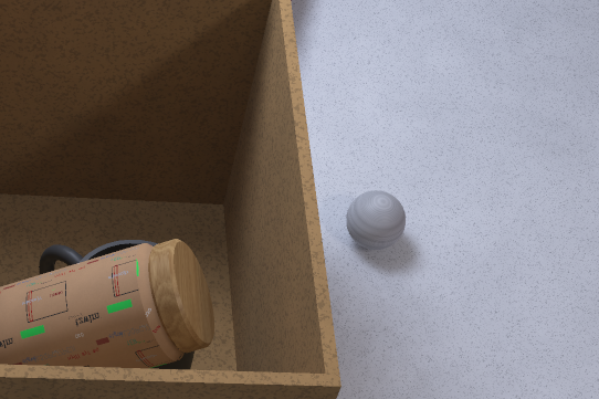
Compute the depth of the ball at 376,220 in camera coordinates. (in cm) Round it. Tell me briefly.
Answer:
105cm or so.
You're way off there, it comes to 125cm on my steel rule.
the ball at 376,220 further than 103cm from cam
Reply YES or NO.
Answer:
YES
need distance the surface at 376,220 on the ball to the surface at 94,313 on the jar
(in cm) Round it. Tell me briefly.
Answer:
36cm
